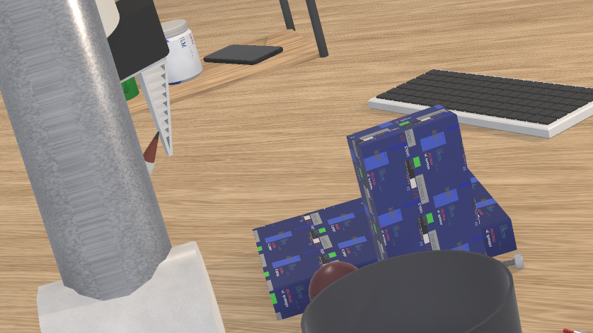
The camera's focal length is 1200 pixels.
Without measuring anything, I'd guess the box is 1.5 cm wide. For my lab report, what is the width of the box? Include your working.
Depth ≈ 104.3 cm
Opposite edges: (363, 200), (470, 178)
Size in the image = sqrt((470 - 363)^2 + (200 - 178)^2) = 109 px
True size = depth * size in the image / focal length = 104.3 * 109 / 1200 = 9.5 cm
